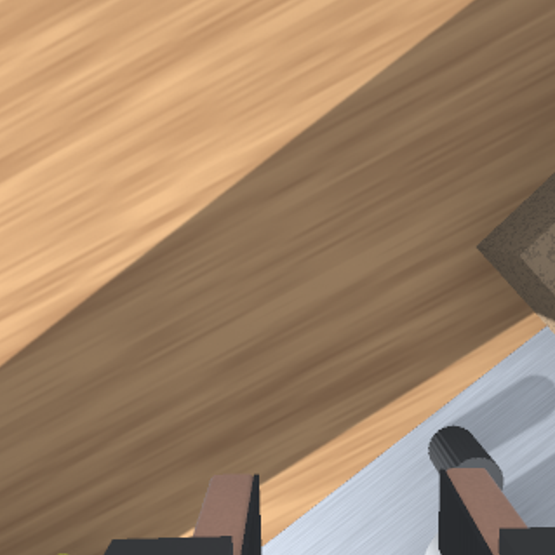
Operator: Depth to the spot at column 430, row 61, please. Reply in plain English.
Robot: I'd estimate 6.5 in.
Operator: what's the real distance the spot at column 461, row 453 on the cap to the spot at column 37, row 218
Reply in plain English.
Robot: Roughly 6.4 in.
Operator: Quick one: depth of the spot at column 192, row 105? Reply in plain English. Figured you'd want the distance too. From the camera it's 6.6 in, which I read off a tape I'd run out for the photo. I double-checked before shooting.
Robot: That's given as 6.6 in.
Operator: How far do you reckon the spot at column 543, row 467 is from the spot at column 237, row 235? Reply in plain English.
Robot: I get 5.6 in.
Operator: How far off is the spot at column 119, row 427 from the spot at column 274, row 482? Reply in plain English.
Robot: It comes to 2.3 in.
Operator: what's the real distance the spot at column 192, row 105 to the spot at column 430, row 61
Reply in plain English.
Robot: 3.1 in
